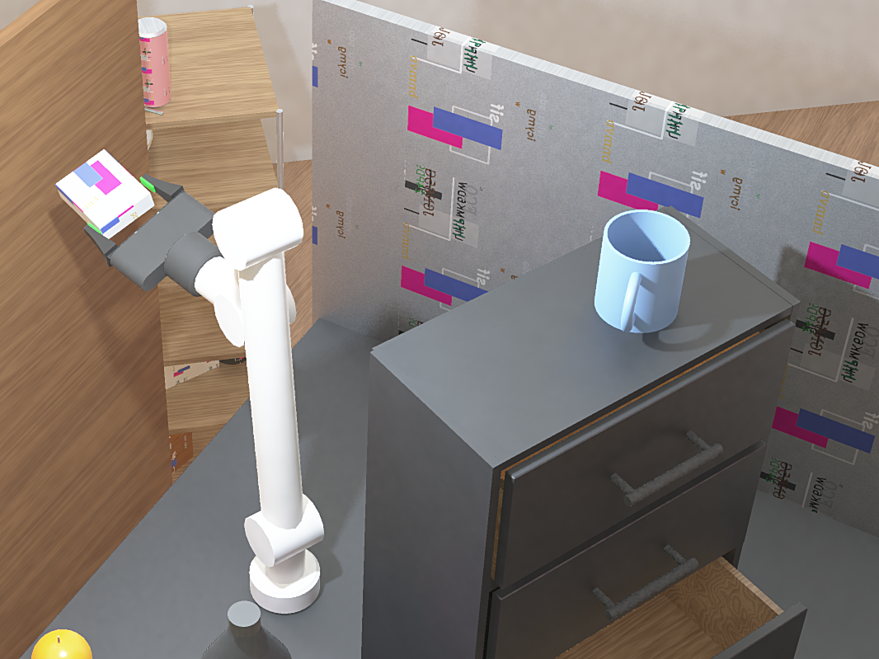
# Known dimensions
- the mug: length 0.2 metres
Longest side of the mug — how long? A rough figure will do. 0.2 metres
